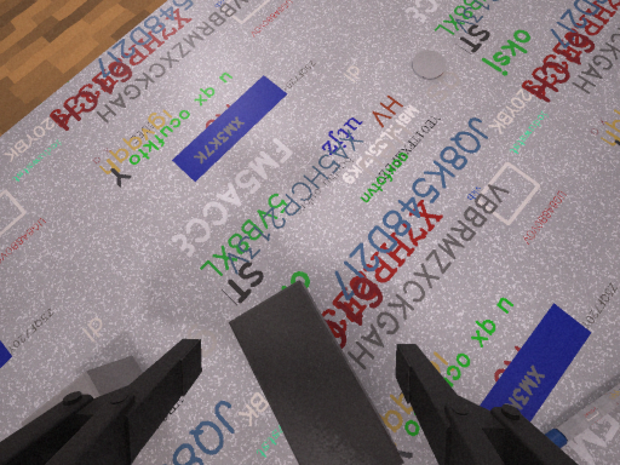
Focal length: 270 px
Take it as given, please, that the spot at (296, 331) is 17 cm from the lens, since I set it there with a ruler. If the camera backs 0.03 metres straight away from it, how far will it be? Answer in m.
It works out to 0.2 metres.
